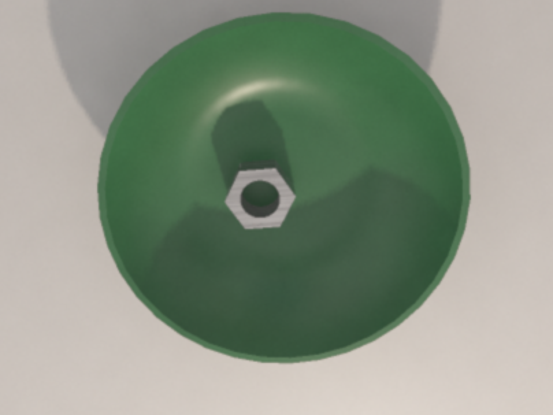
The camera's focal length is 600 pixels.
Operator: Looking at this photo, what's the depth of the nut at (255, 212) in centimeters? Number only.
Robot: 25.7
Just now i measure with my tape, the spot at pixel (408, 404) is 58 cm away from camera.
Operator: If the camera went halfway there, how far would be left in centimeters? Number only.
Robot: 29
